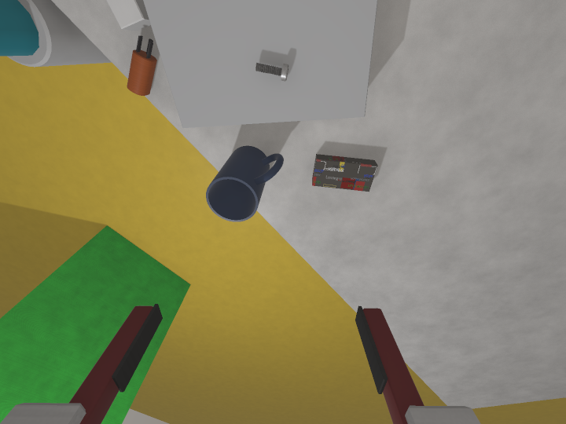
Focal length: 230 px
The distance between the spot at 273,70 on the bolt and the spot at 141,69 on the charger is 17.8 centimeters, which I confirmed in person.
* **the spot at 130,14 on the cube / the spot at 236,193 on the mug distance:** 23.5 centimeters.
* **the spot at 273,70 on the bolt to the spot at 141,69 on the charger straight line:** 17.8 centimeters.
